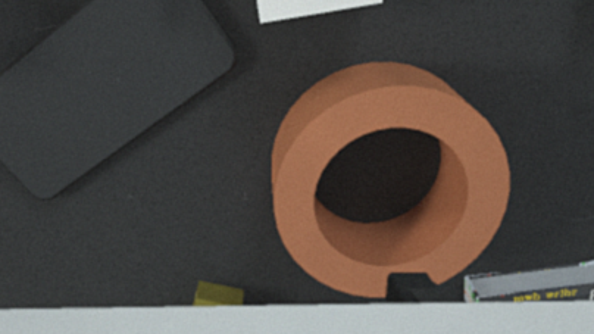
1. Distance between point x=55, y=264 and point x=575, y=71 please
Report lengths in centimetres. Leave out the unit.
31.6
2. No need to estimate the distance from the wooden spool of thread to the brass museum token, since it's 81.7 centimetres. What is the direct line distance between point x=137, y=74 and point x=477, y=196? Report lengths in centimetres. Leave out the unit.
18.2
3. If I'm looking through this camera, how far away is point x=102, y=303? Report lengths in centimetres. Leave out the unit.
37.2
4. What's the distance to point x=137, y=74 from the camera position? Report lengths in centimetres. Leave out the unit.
31.1
